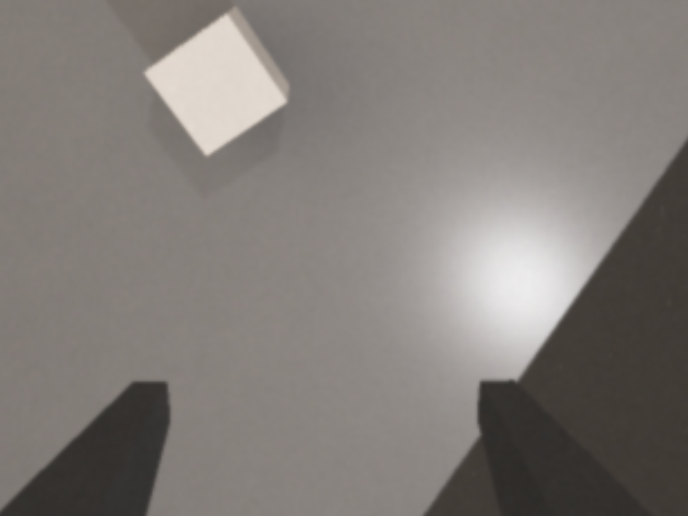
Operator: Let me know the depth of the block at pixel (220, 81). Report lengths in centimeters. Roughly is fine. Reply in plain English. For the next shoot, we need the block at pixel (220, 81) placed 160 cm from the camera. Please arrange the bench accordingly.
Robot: The block at pixel (220, 81) has a depth from the camera of 24 cm.
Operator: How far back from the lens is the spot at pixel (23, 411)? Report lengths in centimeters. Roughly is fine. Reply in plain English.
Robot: The range from the camera to the spot at pixel (23, 411) is 32 cm.
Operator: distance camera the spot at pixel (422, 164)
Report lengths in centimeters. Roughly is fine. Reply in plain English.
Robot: Measured from the camera, the spot at pixel (422, 164) is 29 cm away.
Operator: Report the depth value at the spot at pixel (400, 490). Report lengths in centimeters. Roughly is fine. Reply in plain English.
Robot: The depth of the spot at pixel (400, 490) is 35 cm.
